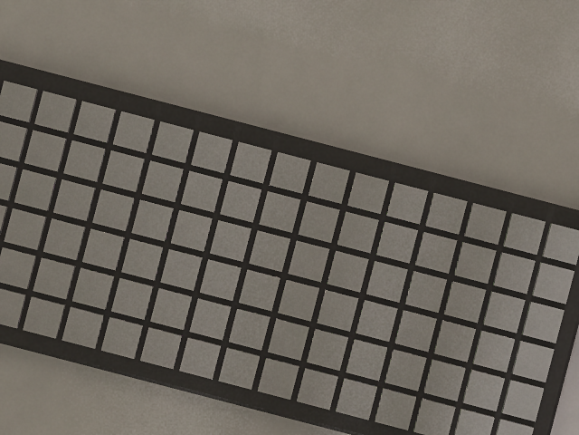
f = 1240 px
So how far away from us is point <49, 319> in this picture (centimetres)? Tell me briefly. Roughly 58.1 cm.
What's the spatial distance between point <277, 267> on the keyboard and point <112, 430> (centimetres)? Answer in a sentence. The distance is about 11.4 cm.
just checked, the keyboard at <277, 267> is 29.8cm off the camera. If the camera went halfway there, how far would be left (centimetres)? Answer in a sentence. Going by the figure you gave, it's 14.9 cm.
